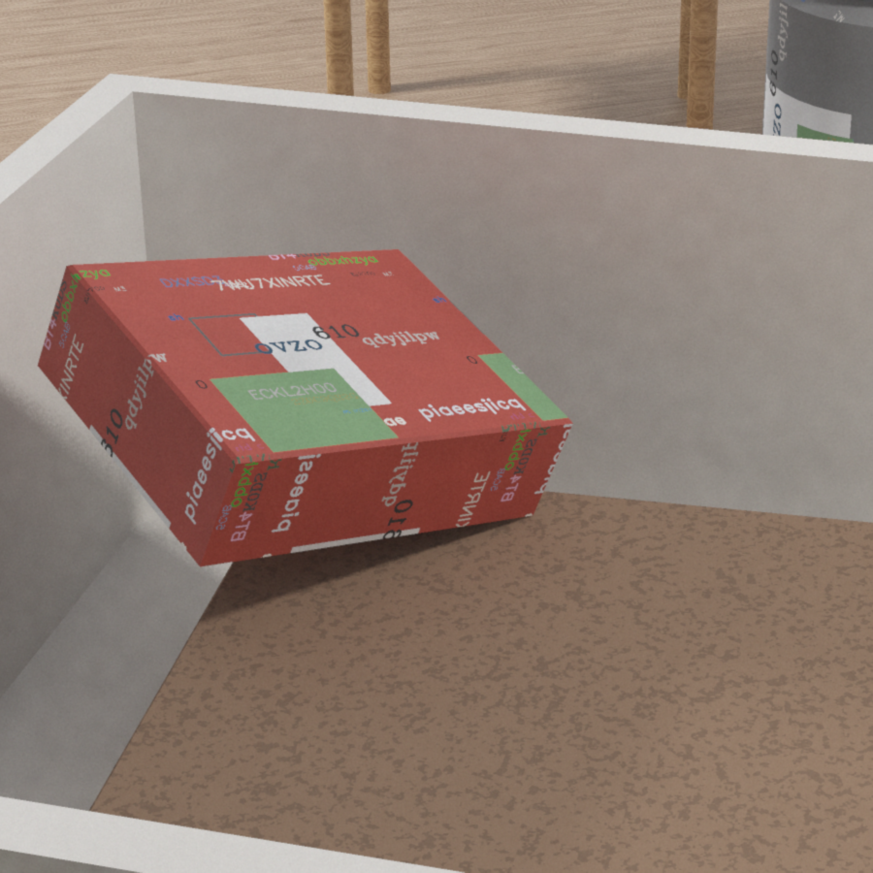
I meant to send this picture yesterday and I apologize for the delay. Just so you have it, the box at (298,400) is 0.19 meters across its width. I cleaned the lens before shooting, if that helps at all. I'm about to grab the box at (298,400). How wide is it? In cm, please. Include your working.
True size = 19.0 cm (as stated)
There's nothing to calculate: the width is 19.0 cm.
